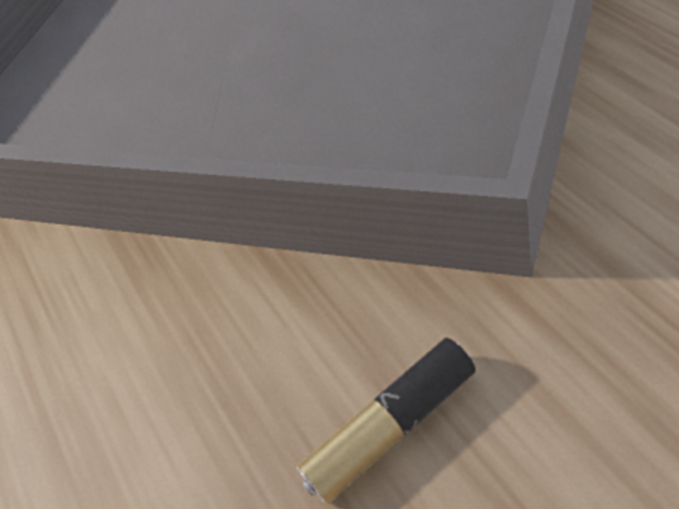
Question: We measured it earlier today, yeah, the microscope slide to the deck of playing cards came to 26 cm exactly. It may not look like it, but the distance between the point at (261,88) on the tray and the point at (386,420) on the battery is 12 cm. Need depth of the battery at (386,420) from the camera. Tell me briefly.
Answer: The battery at (386,420) is at a depth of 13.8 cm.

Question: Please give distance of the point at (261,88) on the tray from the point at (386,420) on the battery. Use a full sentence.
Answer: As the crow flies, the point at (261,88) on the tray to the point at (386,420) on the battery is 12 cm.

